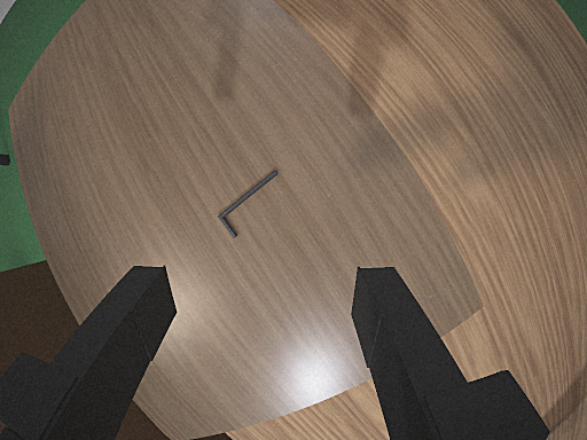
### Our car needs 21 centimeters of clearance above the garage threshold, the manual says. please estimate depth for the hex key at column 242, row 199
17.4 centimeters

